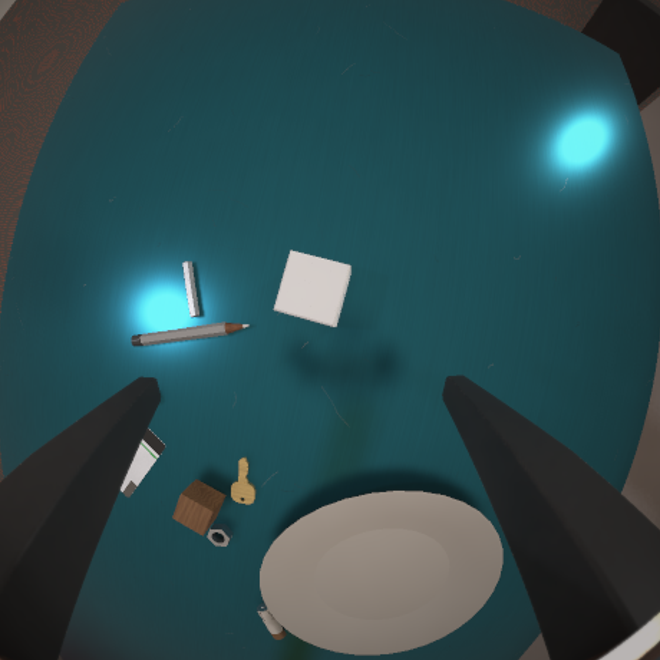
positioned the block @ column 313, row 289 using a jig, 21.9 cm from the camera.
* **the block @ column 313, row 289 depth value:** 21.9 cm
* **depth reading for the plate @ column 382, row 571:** 25.6 cm
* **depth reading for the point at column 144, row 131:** 27 cm
